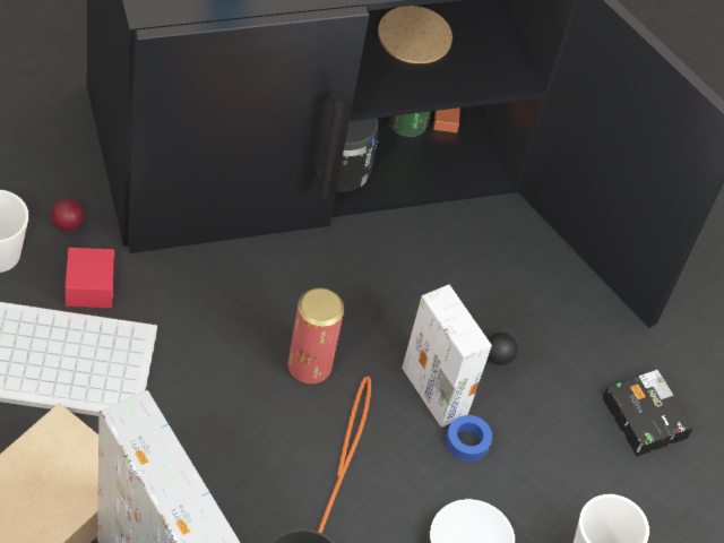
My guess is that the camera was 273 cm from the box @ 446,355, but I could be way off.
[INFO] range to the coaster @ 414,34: 221 cm
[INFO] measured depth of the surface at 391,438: 211 cm
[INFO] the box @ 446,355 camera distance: 204 cm
